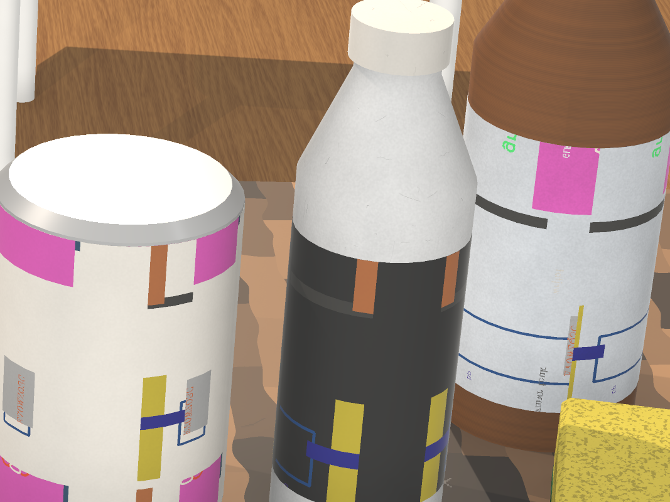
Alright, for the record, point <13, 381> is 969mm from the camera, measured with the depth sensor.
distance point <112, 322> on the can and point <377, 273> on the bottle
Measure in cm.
It comes to 9.2 cm.
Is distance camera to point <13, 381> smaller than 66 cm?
No
